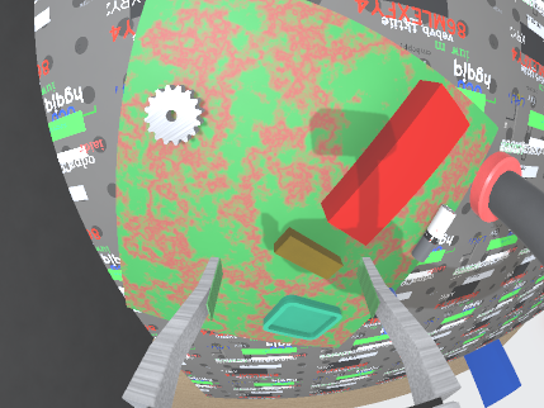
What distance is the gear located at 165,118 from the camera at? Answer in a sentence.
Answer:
The camera is 17.1 cm from the gear located at 165,118.
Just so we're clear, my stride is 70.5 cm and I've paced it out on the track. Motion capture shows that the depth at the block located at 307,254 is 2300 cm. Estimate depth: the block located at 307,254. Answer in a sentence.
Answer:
About 23.7 cm, going by the photo. Is 2300 cm a typo?
